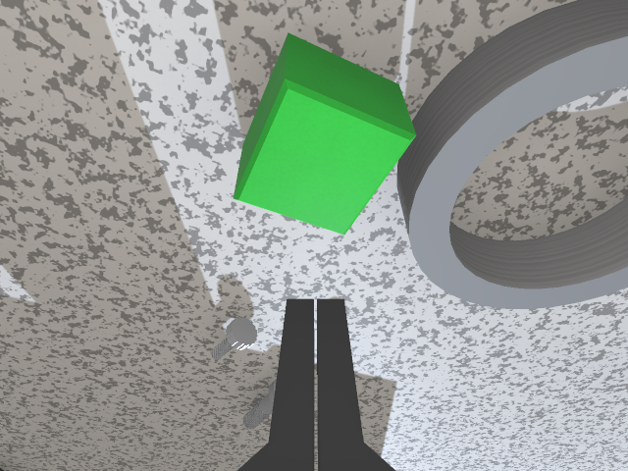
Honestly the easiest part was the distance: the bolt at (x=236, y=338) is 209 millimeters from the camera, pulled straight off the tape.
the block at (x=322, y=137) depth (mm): 110
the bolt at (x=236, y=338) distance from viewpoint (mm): 209
